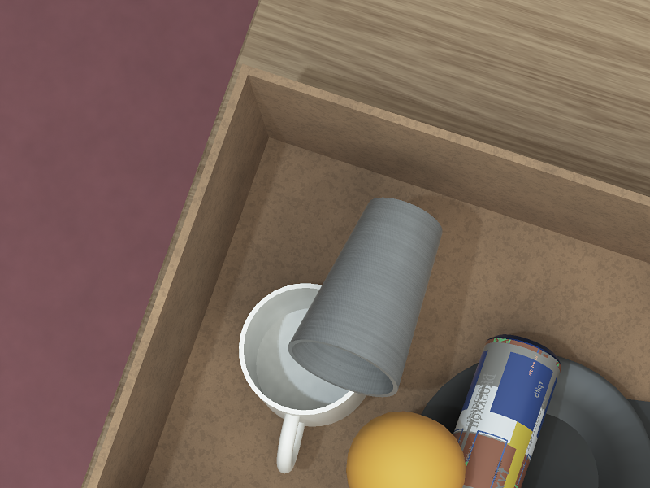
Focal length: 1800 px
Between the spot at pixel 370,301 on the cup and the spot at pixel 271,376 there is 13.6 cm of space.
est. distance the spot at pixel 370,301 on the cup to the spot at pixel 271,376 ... 13.6 cm.
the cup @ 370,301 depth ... 84.7 cm.
